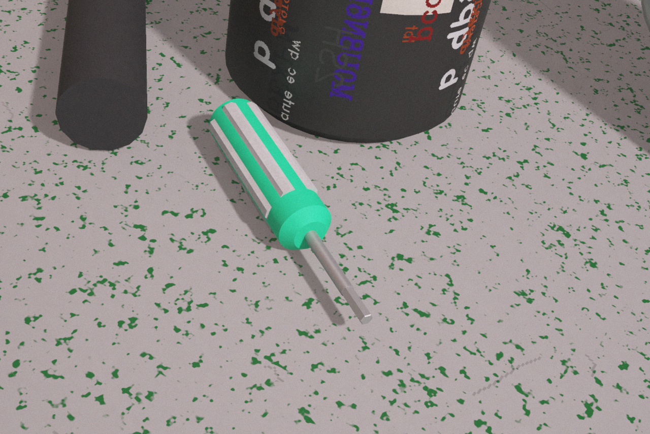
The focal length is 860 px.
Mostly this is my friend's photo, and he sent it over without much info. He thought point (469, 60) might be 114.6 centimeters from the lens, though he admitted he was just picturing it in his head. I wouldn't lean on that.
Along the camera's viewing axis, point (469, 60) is 27.4 centimeters out.
